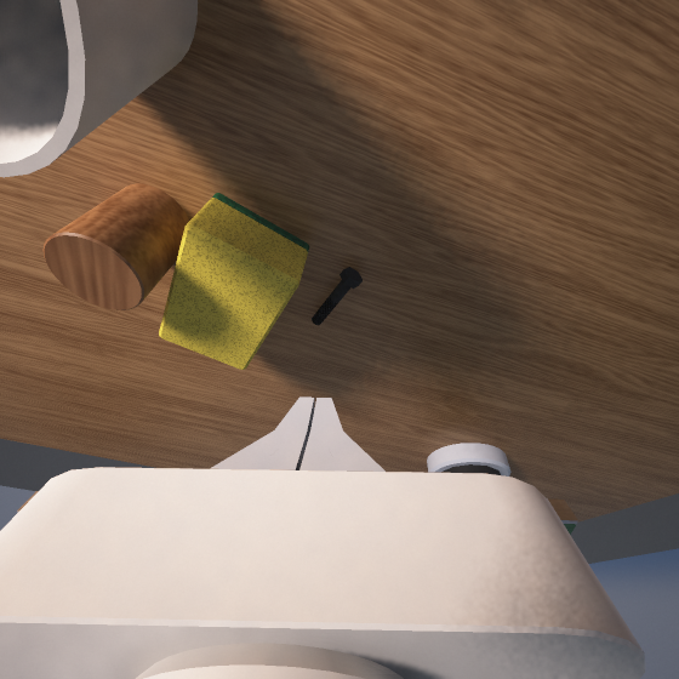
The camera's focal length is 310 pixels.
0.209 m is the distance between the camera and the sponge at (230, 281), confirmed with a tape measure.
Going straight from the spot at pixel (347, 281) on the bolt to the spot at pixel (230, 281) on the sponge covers 0.088 m.
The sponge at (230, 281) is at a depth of 0.209 m.
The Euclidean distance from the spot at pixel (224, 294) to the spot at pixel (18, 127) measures 0.118 m.
